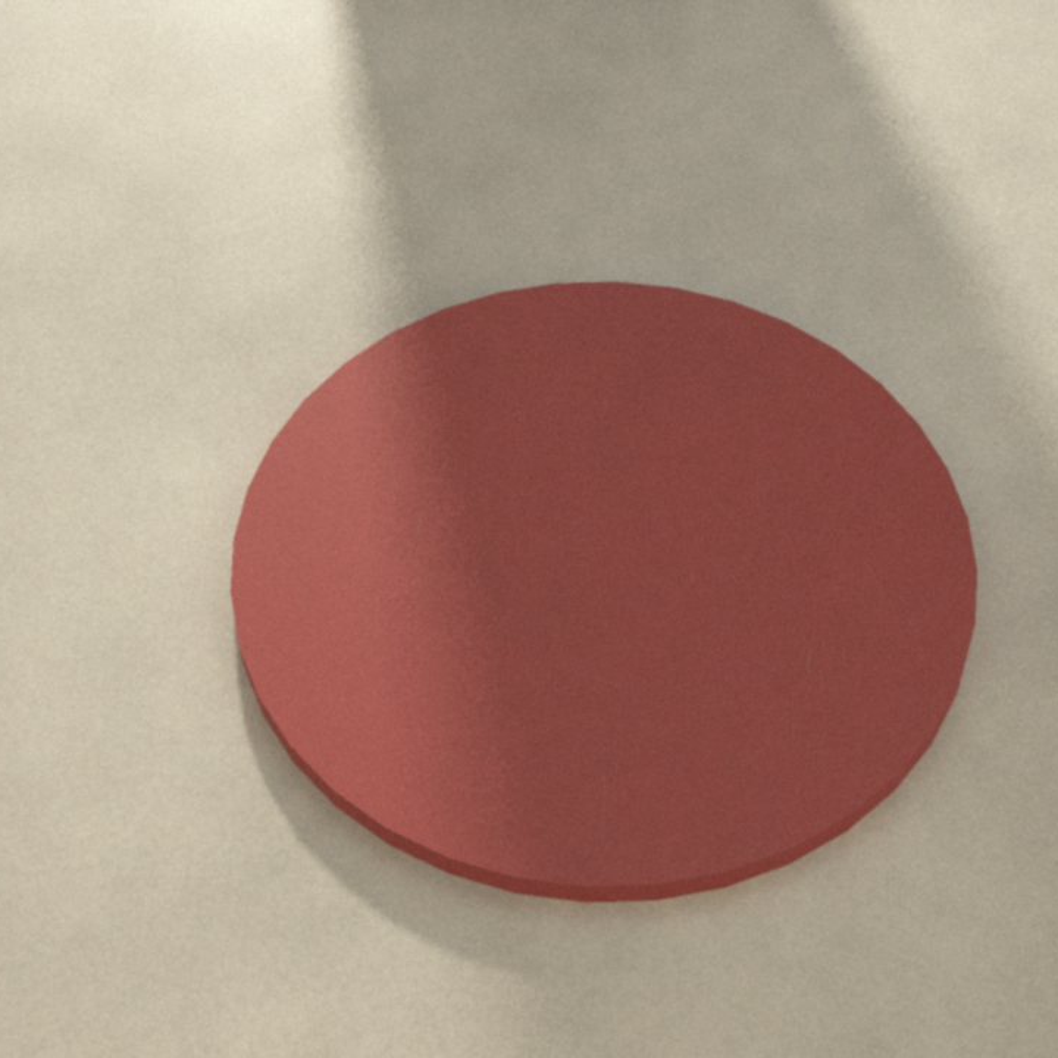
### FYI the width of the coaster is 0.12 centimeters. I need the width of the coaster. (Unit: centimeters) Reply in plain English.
0.12 centimeters can't be right. It looks like about 9.4 centimeters.

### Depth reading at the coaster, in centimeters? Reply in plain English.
About 29.1 centimeters from the camera.

